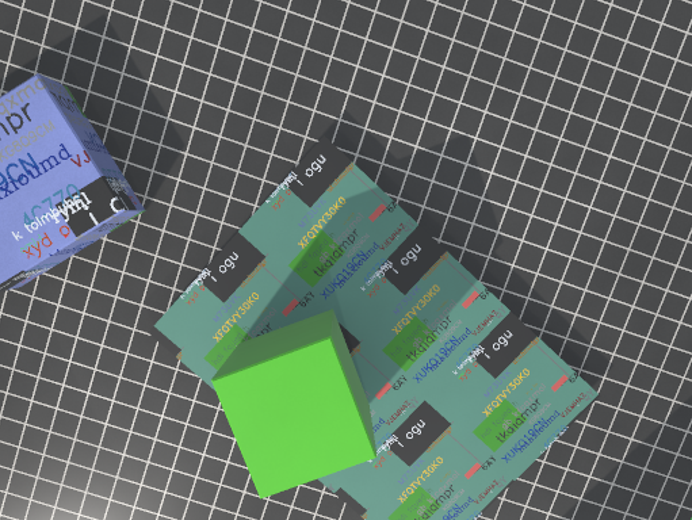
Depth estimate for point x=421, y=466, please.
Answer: 25.8 centimetres
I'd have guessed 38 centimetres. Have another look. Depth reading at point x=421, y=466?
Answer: 25.8 centimetres
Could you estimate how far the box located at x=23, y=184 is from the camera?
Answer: 23 centimetres
